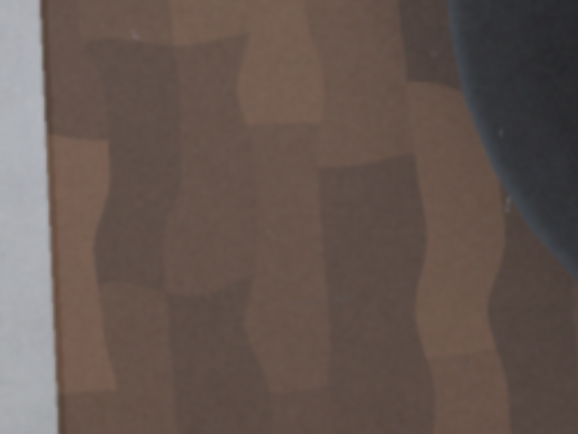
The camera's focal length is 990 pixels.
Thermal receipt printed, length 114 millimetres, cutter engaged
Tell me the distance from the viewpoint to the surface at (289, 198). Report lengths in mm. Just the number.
198
